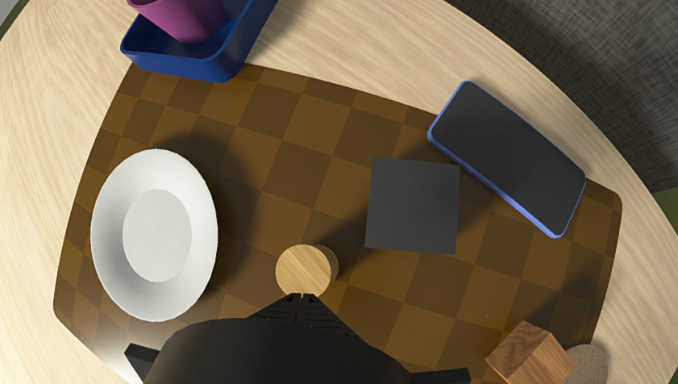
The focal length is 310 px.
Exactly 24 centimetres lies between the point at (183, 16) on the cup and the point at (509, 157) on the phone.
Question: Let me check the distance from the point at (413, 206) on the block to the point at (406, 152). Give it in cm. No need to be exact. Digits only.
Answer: 6

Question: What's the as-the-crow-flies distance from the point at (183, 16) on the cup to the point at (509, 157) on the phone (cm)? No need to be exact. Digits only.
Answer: 24

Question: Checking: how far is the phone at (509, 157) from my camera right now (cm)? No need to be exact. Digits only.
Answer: 18

